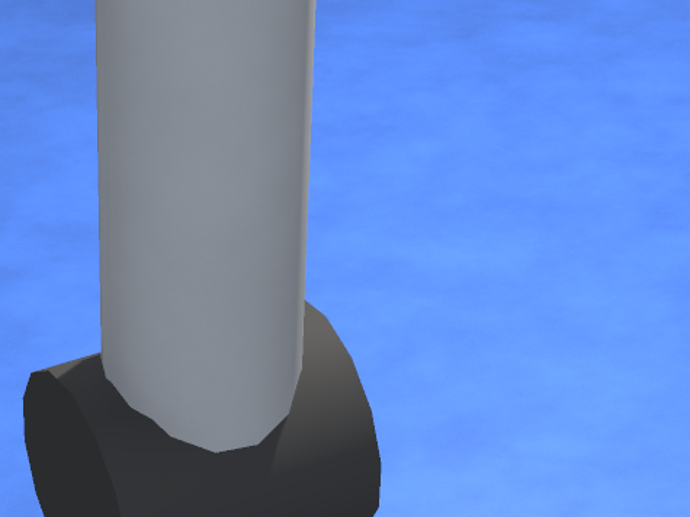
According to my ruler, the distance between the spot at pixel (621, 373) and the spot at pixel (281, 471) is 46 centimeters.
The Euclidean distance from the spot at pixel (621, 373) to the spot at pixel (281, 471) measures 46 centimeters.
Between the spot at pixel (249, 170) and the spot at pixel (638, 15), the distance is 92 centimeters.
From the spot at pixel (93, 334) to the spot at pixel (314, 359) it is 51 centimeters.
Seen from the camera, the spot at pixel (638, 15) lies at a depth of 166 centimeters.
